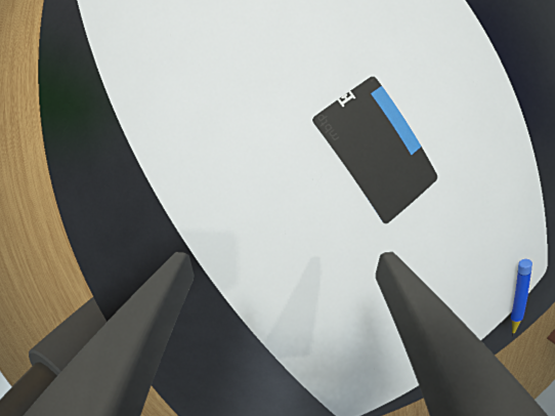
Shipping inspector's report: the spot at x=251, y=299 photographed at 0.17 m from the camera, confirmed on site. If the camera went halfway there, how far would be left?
0.085 m.
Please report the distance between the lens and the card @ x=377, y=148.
Approximately 0.15 m.
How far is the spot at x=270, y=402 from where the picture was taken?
Approximately 0.195 m.
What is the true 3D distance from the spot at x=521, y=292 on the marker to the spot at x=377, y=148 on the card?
Approximately 0.229 m.
